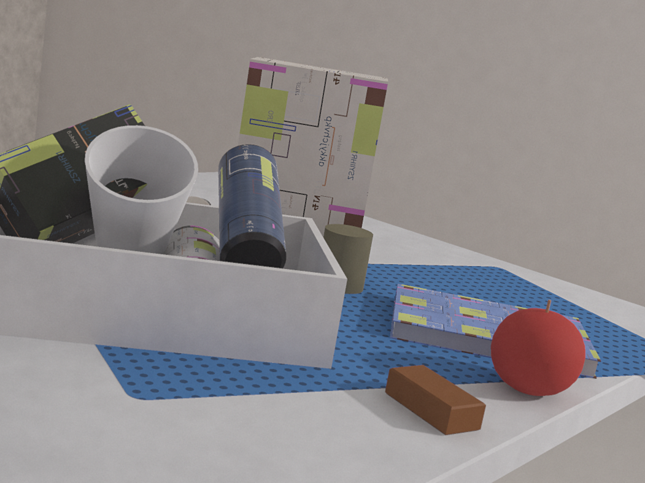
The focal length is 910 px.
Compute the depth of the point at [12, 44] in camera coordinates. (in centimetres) 472.8 cm from the camera.
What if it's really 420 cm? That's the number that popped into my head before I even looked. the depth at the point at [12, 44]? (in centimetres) The camera is 472.8 cm from the point at [12, 44].
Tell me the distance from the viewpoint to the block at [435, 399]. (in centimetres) The block at [435, 399] sits about 64.2 cm away.
